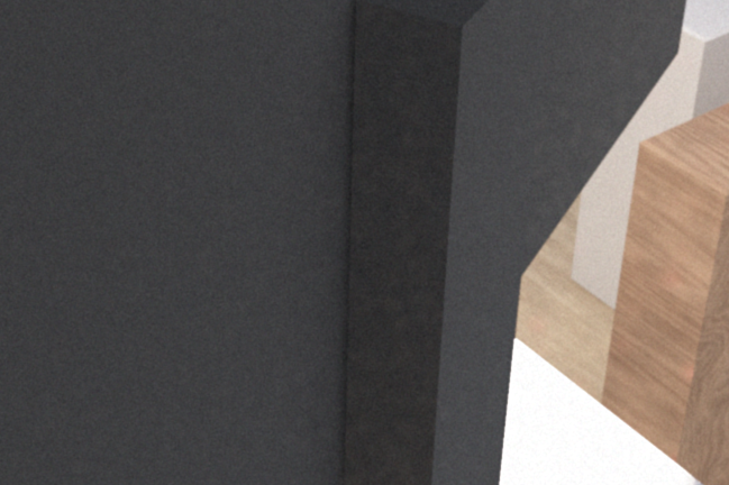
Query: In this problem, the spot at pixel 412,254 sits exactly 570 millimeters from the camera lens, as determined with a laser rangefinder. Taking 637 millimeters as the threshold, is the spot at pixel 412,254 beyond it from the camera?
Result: Nope
